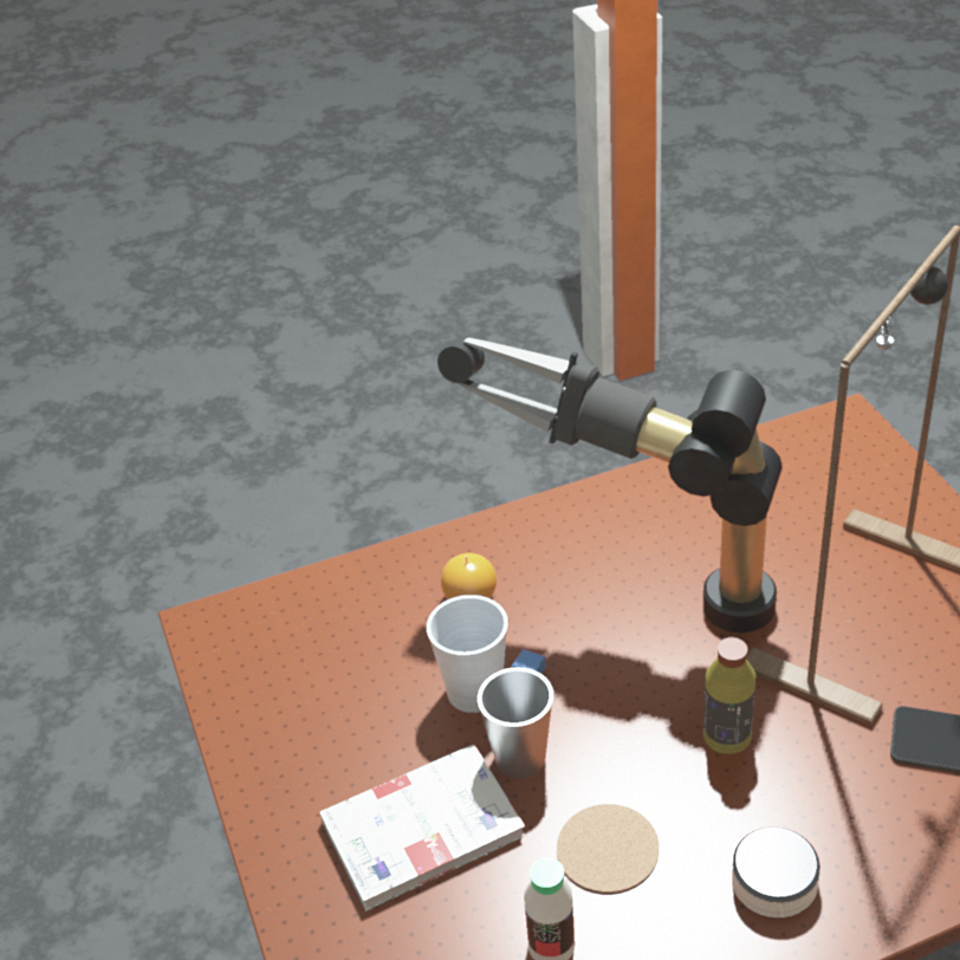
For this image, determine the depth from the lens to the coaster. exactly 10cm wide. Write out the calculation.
Physical size ~ 10.0 cm (as stated)
Edges: (556, 848), (659, 848)
Apparent size = 659 - 556 = 103 px
Focal length ~ 1470 px
Distance = focal length * physical size / apparent size = 1470 * 10.0 / 103 = 142.7 cm
